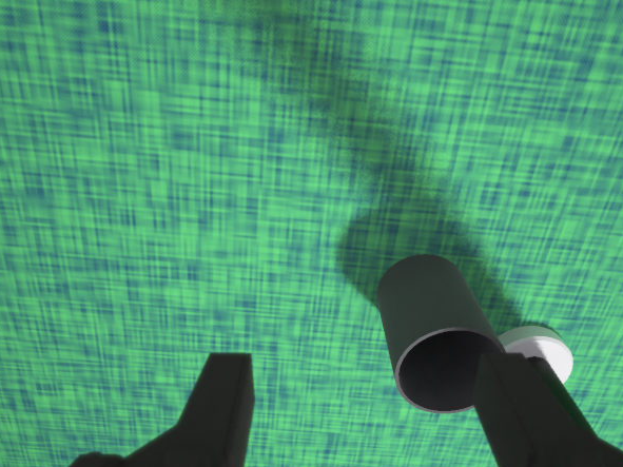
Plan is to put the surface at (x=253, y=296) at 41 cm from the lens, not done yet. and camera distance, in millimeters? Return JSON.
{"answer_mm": 462}
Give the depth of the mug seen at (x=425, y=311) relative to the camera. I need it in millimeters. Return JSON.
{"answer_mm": 363}
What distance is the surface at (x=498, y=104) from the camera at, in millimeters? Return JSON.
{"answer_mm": 379}
